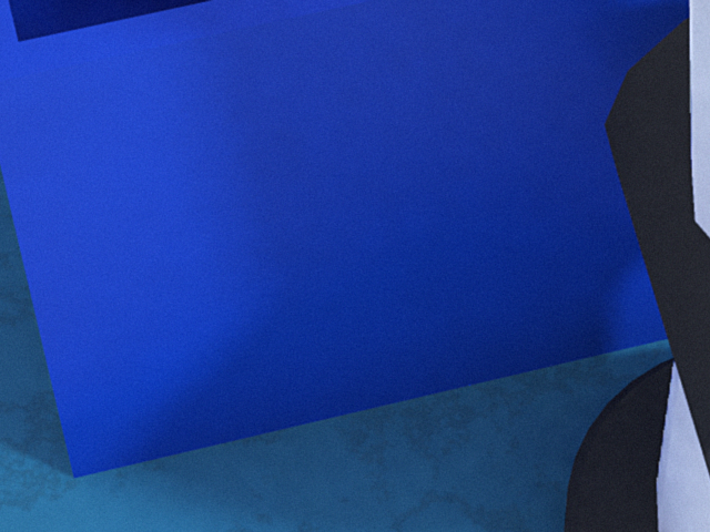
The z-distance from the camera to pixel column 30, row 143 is 73.2 cm.
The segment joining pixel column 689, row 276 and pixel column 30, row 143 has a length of 19.8 cm.
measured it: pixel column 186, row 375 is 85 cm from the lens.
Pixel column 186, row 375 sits 85 cm from the camera.
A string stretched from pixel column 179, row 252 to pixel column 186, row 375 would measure 7.1 cm.
